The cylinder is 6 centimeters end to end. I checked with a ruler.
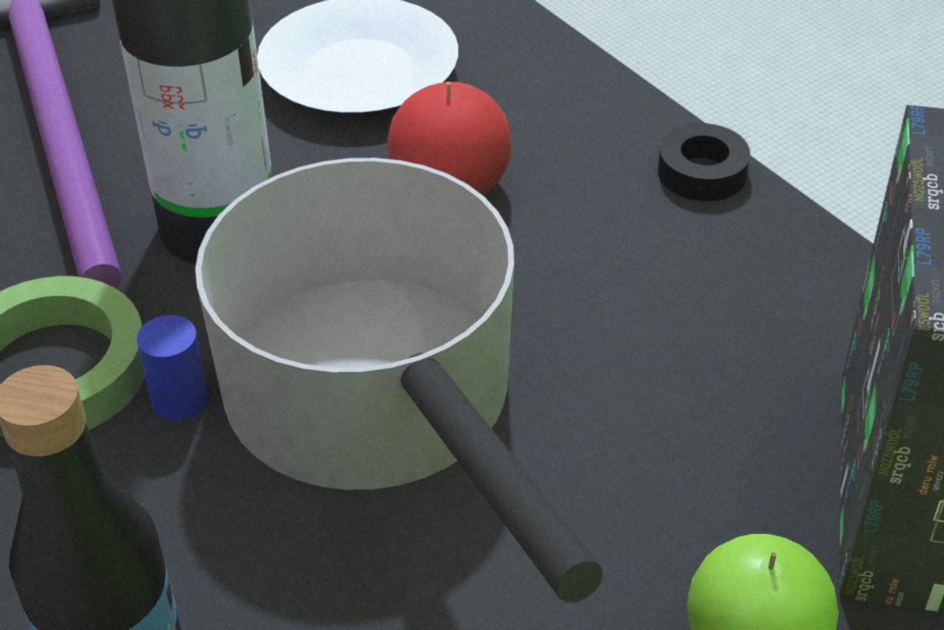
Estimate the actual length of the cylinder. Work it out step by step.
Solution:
Actual span ~ 6.0 cm (given)
So the length is 6.0 cm.
